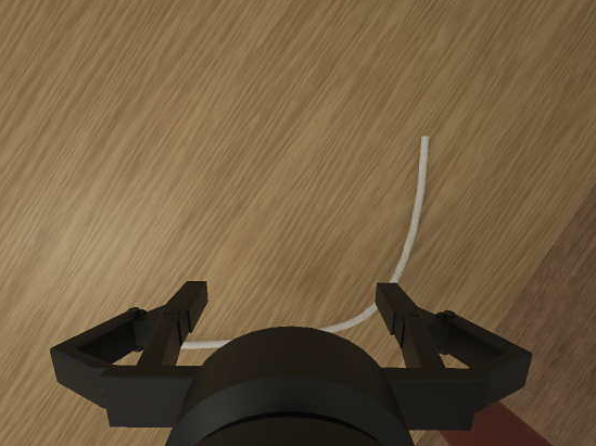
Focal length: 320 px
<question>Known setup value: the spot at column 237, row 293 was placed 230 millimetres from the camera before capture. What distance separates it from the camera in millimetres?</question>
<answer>230 millimetres from the camera.</answer>
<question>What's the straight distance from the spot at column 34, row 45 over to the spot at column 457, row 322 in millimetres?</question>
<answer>Straight line: 294 millimetres.</answer>
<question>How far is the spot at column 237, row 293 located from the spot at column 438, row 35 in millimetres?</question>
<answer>I get 237 millimetres.</answer>
